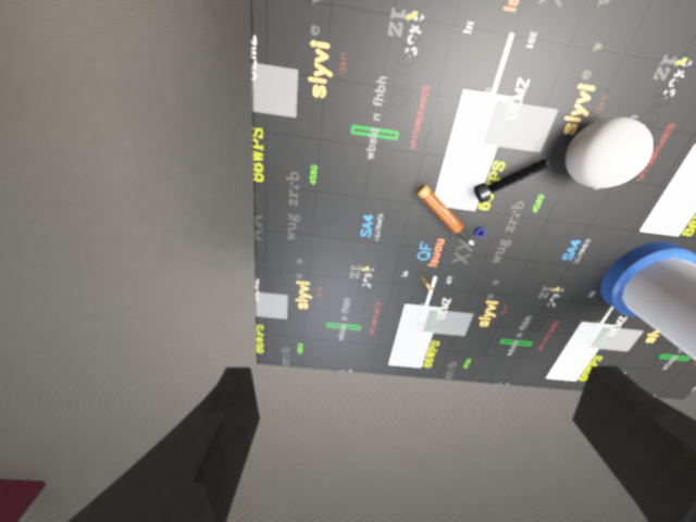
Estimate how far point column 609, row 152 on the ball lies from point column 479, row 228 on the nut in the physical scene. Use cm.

The distance is about 11.7 cm.

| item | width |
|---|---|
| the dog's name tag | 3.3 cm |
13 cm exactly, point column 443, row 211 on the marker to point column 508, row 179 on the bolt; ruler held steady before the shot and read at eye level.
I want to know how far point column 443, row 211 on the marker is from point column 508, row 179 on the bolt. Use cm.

Based on your figure, 13 cm.

